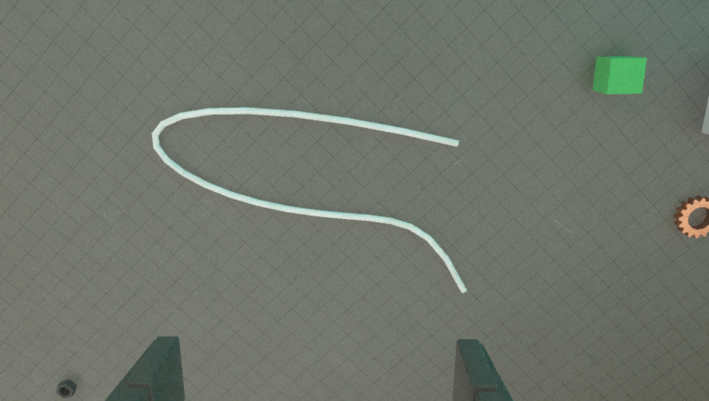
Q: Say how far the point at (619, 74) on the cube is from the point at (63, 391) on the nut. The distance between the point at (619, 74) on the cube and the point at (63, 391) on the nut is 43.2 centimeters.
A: It's 43.2 centimeters, as stated.
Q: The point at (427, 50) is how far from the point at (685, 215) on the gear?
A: I get 19.7 centimeters.
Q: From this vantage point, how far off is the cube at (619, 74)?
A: It's 30.5 centimeters away.
